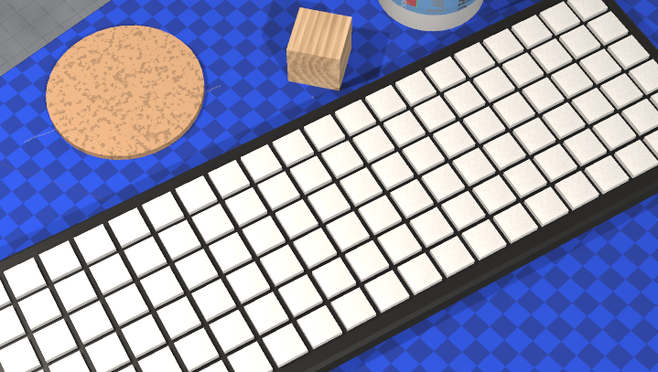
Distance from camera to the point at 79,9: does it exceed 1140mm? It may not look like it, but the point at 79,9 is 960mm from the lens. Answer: No.
